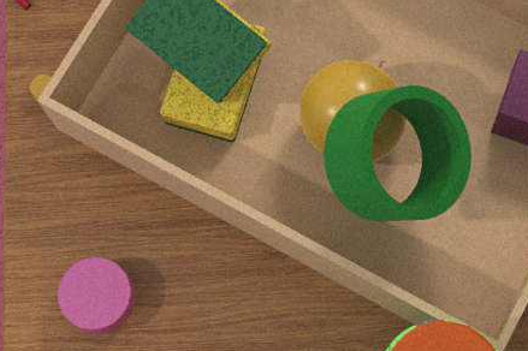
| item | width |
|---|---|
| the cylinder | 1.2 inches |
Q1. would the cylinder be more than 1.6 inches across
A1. no

